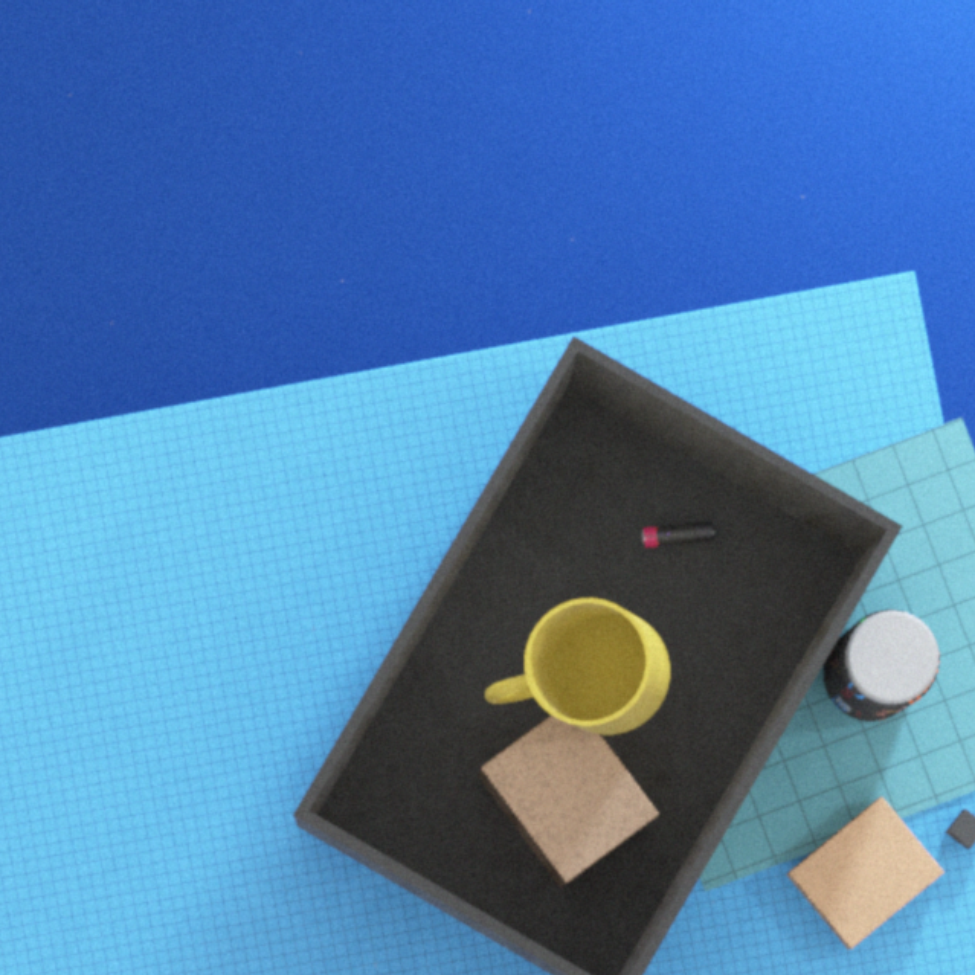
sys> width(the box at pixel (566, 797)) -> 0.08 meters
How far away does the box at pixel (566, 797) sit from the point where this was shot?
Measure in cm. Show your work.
True size = 8.0 cm, as given
Endpoints: (517, 830), (616, 757)
Apparent size = √((616 - 517)² + (830 - 757)²) = 123 px
Focal length ≈ 4670 px
Depth = focal length · true size / apparent size = 4670 · 8.0 / 123 = 303.7 cm
